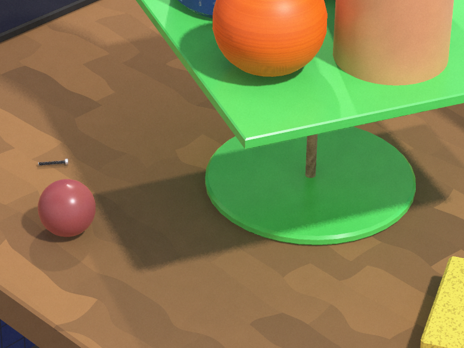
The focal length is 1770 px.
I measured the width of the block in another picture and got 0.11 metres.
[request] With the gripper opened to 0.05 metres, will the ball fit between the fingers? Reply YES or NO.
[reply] YES
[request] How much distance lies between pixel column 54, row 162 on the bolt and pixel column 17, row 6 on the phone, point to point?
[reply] 0.23 metres
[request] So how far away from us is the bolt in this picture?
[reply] 1.3 metres
